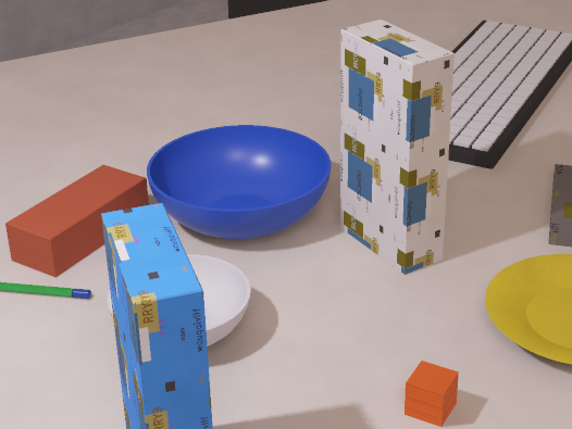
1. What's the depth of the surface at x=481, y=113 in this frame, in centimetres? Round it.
110
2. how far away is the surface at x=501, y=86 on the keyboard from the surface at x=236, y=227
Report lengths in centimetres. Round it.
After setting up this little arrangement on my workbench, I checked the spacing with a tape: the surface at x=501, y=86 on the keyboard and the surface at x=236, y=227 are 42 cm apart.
42
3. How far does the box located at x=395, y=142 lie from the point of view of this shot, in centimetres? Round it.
83
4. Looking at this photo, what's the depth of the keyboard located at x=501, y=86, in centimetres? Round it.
116
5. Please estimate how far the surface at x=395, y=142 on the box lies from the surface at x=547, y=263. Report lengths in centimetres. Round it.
16
